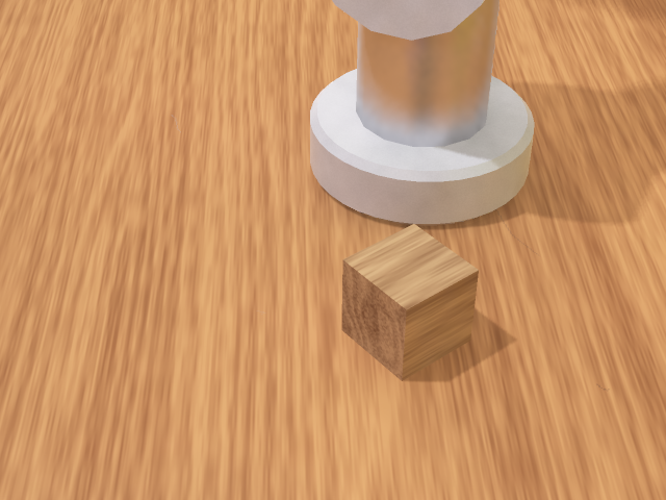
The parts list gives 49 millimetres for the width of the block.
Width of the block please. 49 millimetres.
